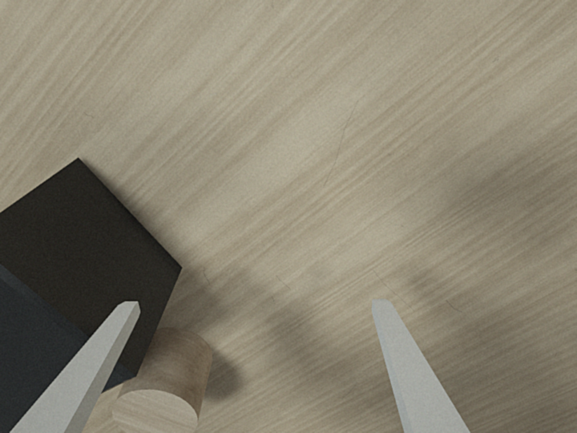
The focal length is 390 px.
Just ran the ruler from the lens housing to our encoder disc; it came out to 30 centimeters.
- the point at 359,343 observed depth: 16 centimeters
